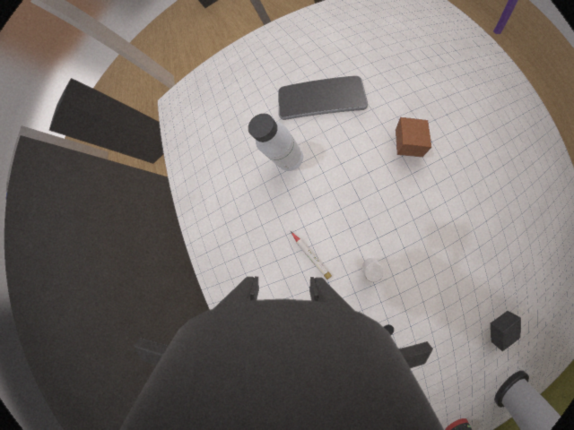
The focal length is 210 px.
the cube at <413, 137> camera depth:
226 mm
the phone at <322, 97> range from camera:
299 mm
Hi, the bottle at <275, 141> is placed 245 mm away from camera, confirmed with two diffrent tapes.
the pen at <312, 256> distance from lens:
311 mm
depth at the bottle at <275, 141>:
245 mm
